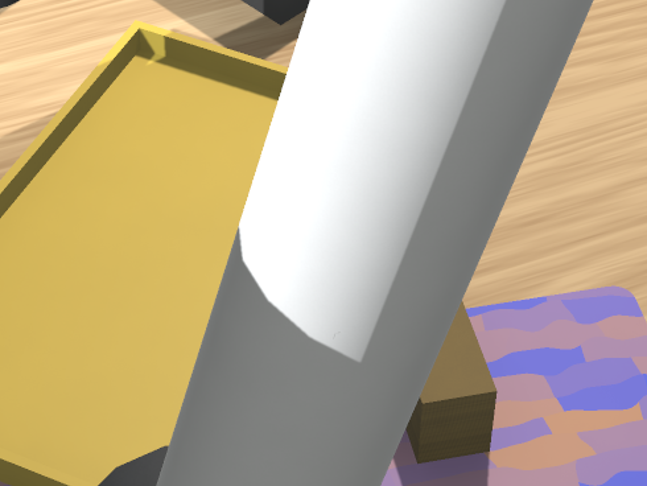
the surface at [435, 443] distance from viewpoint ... 92.4 cm.
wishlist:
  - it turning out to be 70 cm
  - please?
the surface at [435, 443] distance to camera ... 92.4 cm.
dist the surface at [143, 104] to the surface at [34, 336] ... 18.1 cm.
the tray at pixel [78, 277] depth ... 101.1 cm.
